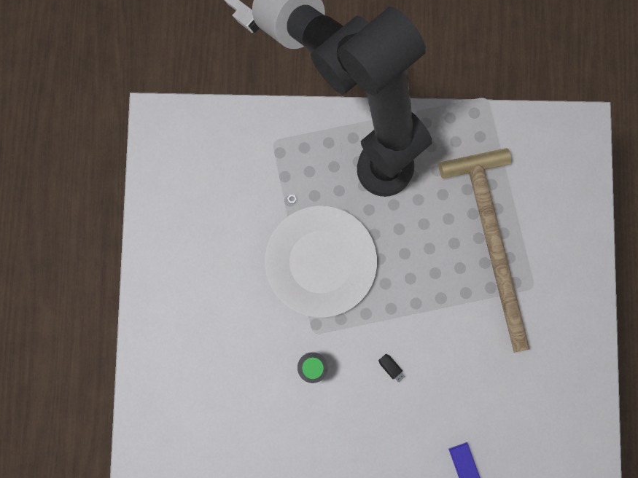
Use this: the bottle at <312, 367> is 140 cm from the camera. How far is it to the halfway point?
70 cm
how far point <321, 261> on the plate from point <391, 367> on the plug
about 24.2 cm
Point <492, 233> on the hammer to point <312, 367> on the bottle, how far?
about 44 cm
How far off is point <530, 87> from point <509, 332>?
about 131.6 cm
